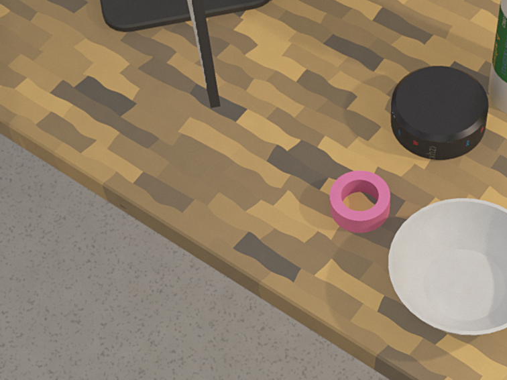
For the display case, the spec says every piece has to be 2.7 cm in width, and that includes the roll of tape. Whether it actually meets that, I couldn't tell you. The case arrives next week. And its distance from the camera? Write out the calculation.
True size ~ 4.9 cm
Endpoints: (330, 201), (389, 201)
Apparent size = 389 - 330 = 59 px
Focal length ~ 1150 px
Depth = focal length * true size / apparent size = 1150 * 4.9 / 59 = 95.5 cm
